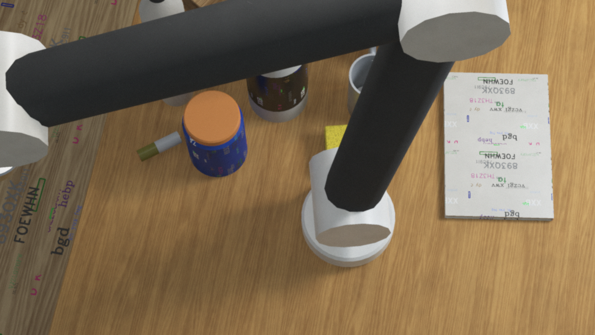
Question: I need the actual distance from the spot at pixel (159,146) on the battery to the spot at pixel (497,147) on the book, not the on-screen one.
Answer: Roughly 485 millimetres.

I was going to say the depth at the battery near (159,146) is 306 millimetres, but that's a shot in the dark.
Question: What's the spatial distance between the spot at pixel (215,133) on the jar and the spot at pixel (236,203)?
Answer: Roughly 143 millimetres.

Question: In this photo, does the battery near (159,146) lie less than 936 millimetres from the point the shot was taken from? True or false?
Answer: False.

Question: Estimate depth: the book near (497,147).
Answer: Roughly 1794 millimetres.

